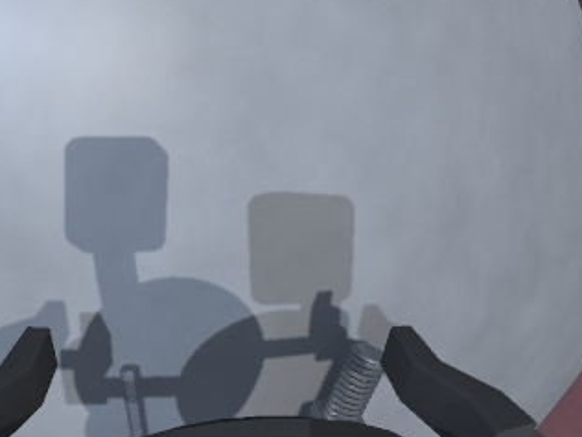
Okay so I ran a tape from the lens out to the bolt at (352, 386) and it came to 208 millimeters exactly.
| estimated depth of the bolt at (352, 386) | 208 millimeters |
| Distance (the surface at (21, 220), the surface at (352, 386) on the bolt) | 183 millimeters |
